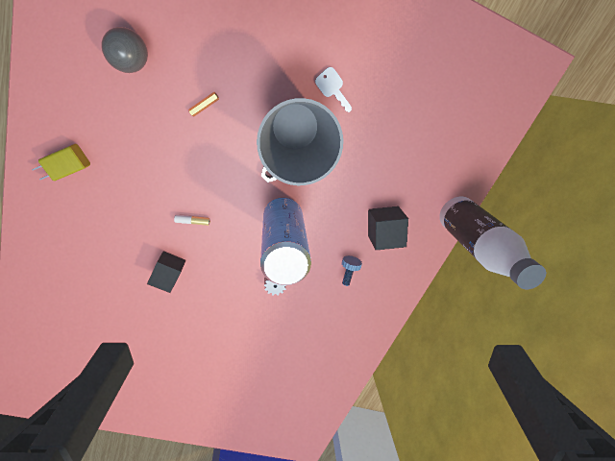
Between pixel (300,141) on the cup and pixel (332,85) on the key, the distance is 74 millimetres.
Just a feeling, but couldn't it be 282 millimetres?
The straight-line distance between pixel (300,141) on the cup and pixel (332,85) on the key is 74 millimetres.
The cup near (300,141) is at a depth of 442 millimetres.
